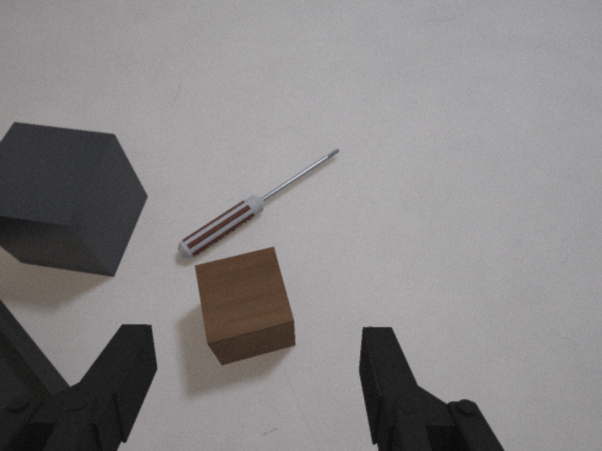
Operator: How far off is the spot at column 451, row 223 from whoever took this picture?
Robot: That's 26.6 centimetres.
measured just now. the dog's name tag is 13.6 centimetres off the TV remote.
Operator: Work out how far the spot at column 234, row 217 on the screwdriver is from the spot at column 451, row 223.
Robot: Approximately 13.1 centimetres.
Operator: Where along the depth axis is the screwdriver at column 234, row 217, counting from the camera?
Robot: 25.5 centimetres from the camera.
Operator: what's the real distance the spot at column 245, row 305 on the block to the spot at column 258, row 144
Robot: That's roughly 13.8 centimetres.
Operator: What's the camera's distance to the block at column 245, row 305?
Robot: Roughly 19.8 centimetres from the viewpoint.
